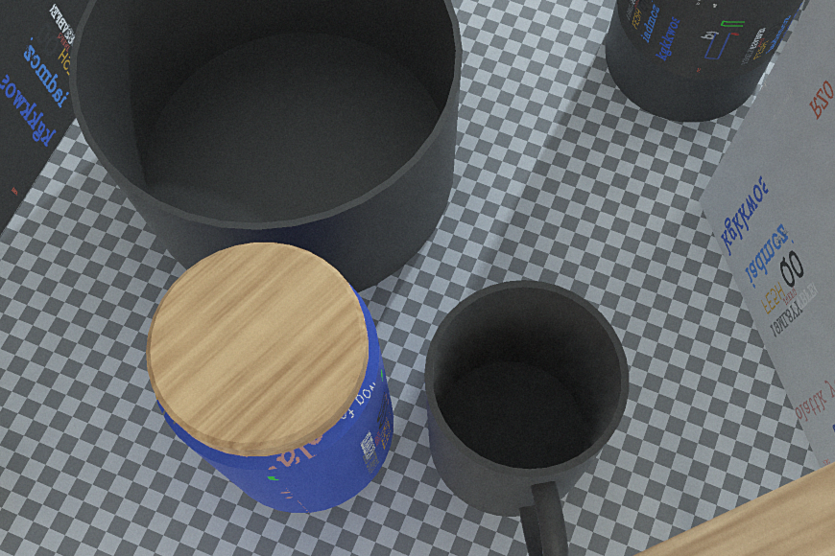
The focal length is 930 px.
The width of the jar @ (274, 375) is 79 mm.
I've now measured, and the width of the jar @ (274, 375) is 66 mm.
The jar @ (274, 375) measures 66 mm across.
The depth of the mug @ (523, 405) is 373 mm.
